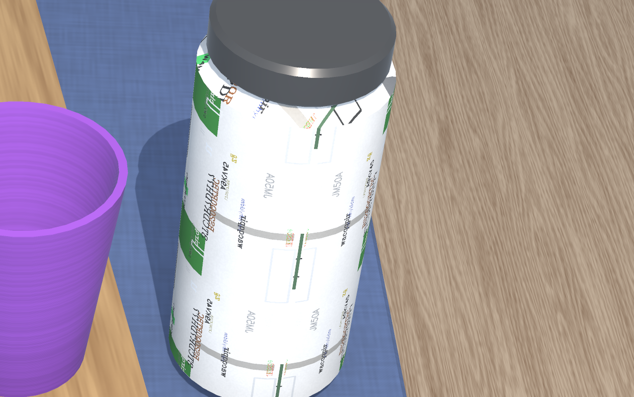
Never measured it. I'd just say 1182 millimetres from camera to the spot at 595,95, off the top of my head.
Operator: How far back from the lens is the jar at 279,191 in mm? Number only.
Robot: 610
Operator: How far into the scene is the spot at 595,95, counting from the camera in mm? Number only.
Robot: 2401
